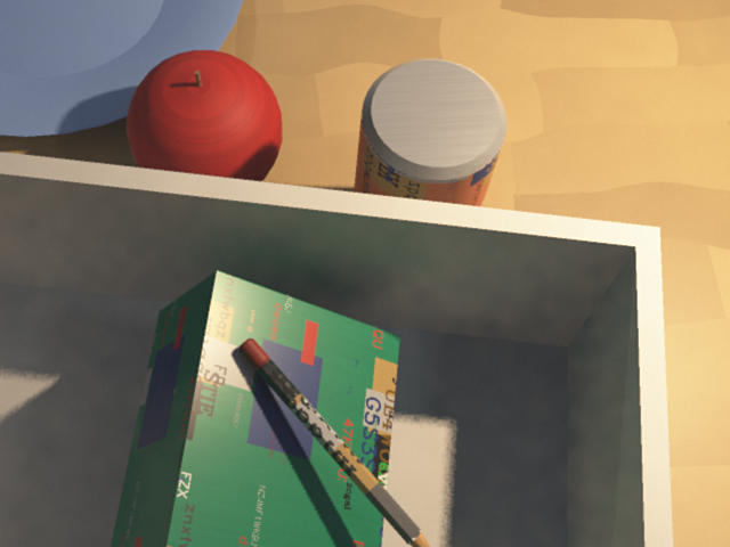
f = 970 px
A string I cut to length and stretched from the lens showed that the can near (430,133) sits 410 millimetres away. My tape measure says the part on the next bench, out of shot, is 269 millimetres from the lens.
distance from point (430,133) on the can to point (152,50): 218 millimetres
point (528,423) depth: 476 millimetres
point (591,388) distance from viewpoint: 439 millimetres
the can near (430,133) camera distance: 410 millimetres
